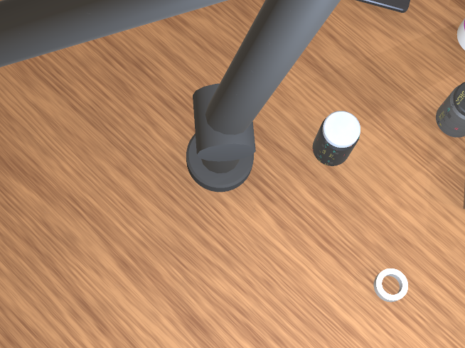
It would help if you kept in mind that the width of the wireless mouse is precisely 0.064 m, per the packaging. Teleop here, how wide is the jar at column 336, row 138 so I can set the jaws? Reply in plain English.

The width across the jar at column 336, row 138 works out to 0.06 m.

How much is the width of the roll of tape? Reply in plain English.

Measured across, the roll of tape comes to 0.05 m.

